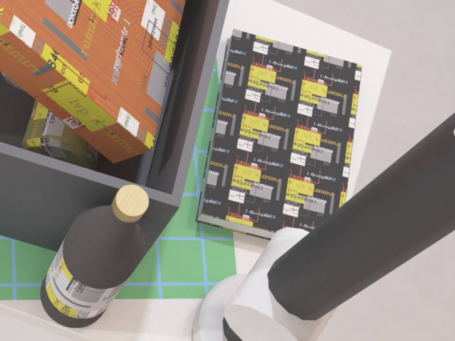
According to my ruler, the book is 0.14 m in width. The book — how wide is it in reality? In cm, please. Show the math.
Physical size ≈ 14.0 cm, as given
So the width is 14.0 cm.
